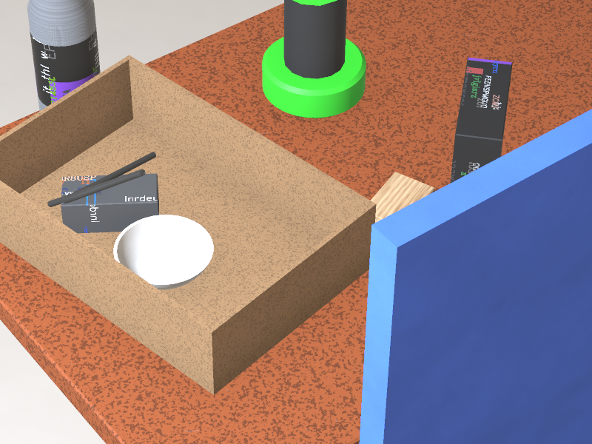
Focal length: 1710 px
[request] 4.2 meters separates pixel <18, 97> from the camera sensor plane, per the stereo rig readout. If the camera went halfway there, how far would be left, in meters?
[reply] 2.1 m
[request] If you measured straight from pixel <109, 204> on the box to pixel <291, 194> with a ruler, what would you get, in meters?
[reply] about 0.22 m
